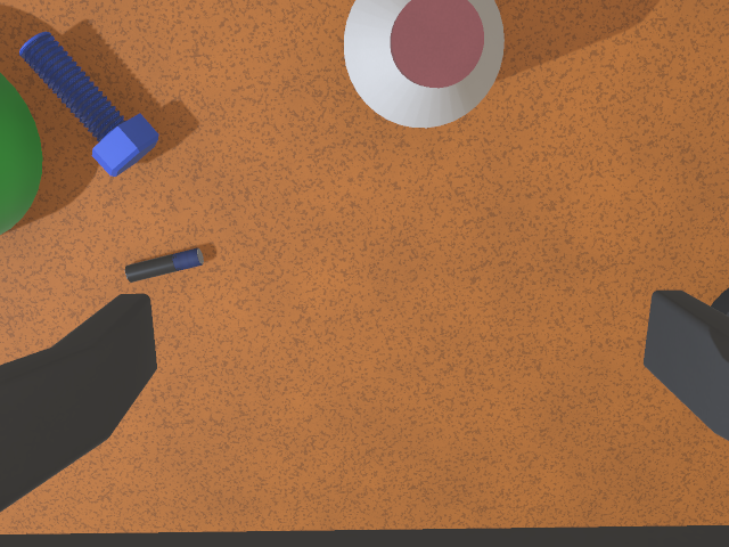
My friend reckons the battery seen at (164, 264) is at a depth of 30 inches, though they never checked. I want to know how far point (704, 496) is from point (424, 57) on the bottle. ~14.9 inches
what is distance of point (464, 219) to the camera ~15.1 inches
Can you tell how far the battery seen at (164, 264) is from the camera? ~14.9 inches
